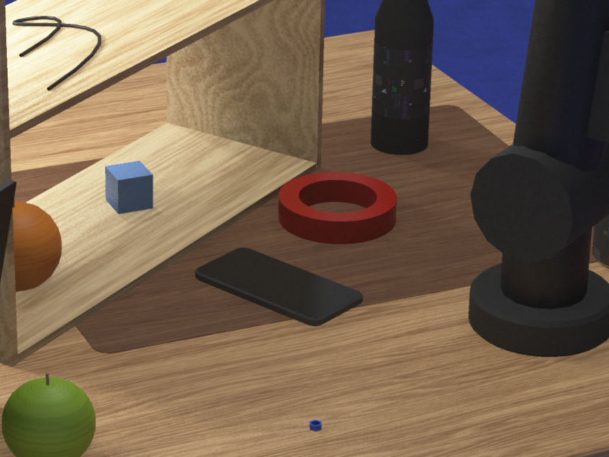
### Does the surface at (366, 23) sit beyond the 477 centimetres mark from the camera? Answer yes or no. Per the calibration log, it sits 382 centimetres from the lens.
No

